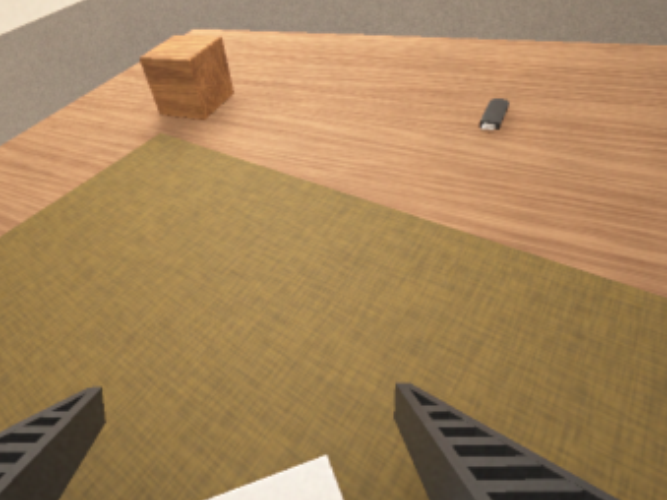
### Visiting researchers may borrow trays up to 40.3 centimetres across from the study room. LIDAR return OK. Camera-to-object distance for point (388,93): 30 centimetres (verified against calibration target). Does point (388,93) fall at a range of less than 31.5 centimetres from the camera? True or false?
True

